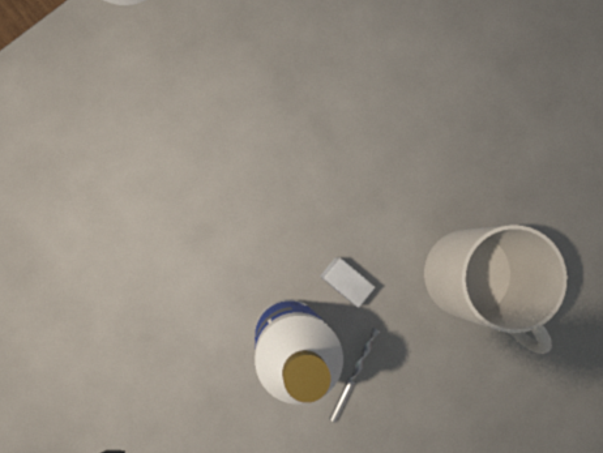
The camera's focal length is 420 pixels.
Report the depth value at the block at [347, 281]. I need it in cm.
39.3 centimetres

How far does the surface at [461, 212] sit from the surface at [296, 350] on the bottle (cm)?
24.5 centimetres

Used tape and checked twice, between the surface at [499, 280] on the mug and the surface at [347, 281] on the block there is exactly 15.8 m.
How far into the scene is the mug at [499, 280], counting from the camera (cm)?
43.3 centimetres

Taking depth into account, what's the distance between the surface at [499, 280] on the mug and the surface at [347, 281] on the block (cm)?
That 15.8 m doesn't fit this picture. I'd estimate 15.8 centimetres.

